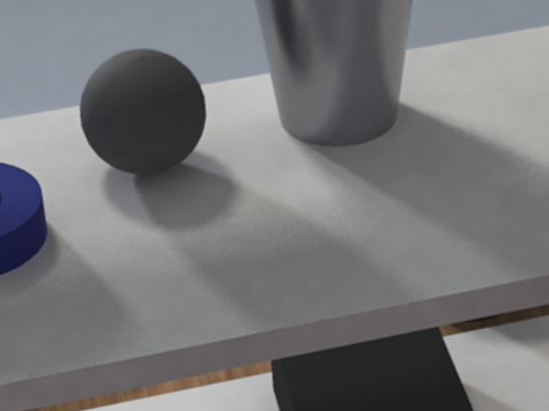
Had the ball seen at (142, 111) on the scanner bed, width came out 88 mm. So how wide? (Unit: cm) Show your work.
Physical size = 8.8 cm (as stated)
There's nothing to calculate: the width is 8.8 cm.
